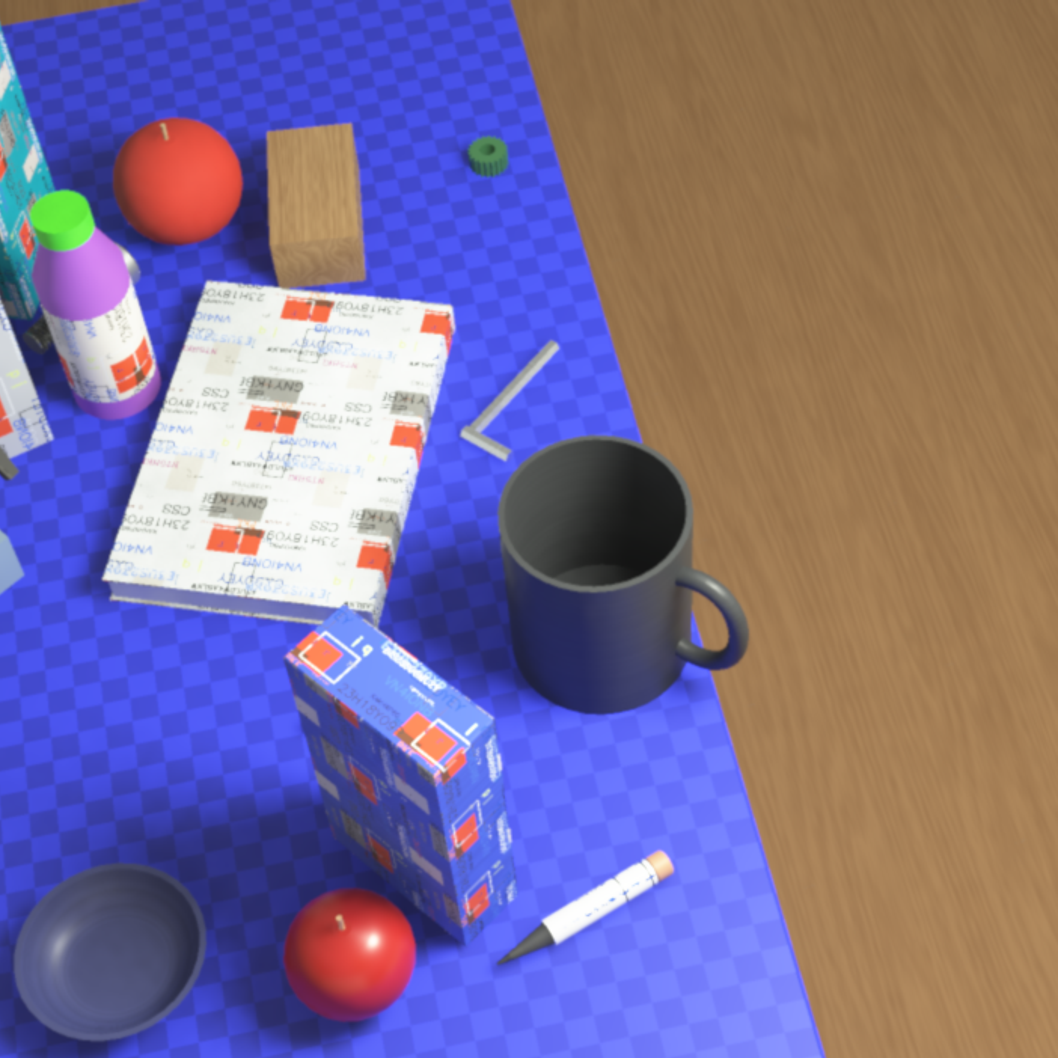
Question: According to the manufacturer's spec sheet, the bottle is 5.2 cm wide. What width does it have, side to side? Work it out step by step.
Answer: Physical span ≈ 5.2 cm (given)
So the width is 5.2 cm.
